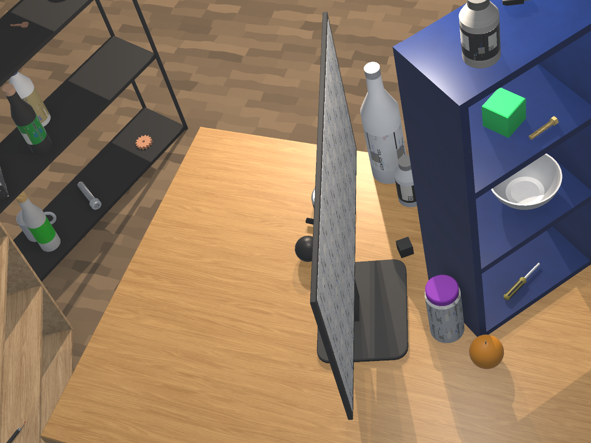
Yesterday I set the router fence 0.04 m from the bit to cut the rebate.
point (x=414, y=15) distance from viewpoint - 3.37 m
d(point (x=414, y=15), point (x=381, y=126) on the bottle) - 1.46 m
